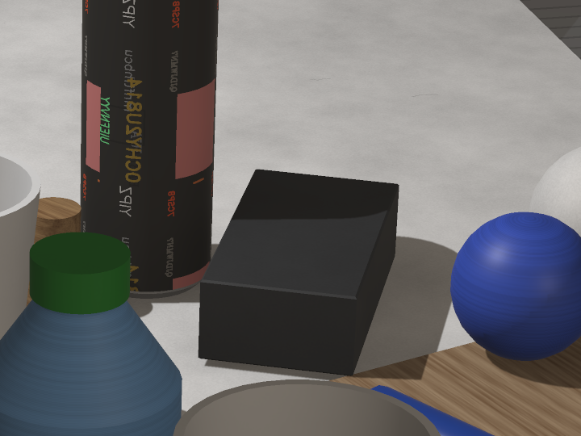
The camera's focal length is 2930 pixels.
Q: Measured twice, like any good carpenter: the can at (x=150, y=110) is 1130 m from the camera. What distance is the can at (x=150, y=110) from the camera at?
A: I think there's been a mix-up: it looks like 1130 mm, not 1130 m.
